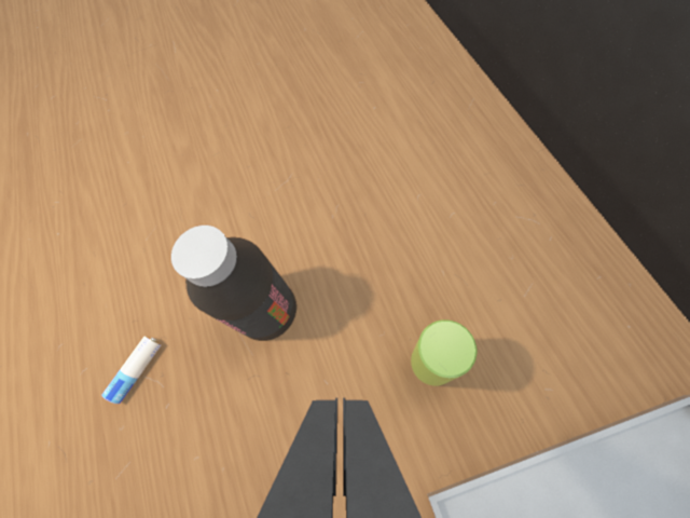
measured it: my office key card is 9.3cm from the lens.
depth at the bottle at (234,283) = 20.6cm
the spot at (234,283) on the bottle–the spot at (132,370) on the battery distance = 14.2cm
